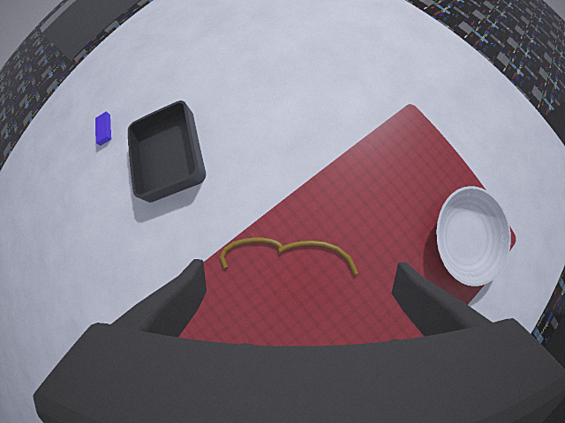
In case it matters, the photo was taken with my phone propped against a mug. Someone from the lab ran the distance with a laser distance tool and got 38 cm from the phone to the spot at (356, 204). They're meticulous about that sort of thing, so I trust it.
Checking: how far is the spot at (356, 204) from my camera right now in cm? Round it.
38 cm
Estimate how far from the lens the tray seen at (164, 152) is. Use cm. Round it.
~42 cm
